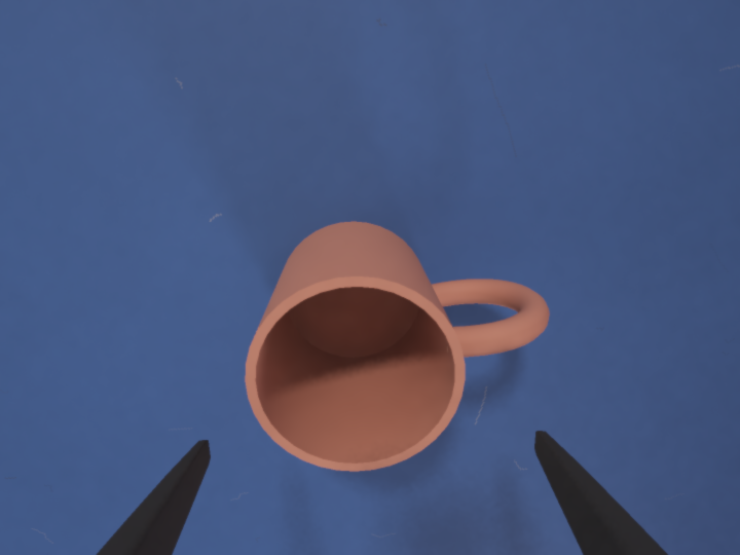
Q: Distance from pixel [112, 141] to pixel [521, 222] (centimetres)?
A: 17 cm
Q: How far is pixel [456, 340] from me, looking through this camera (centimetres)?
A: 14 cm
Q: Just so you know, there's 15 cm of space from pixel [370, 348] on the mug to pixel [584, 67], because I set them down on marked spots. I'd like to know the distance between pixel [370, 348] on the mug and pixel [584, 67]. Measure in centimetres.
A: 15 cm
